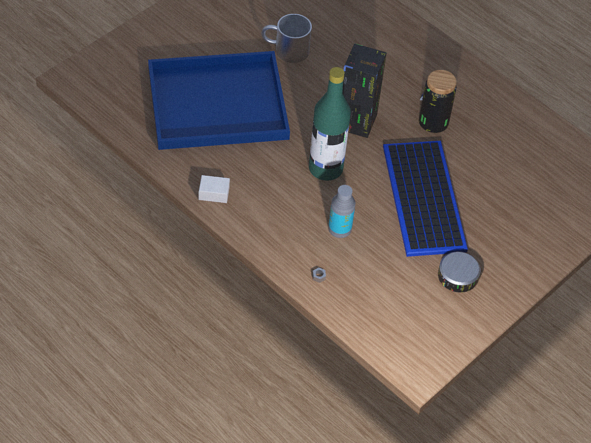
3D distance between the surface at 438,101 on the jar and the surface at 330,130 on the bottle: 1 ft
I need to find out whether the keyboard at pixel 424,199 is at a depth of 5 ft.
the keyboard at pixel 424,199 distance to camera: 10 ft
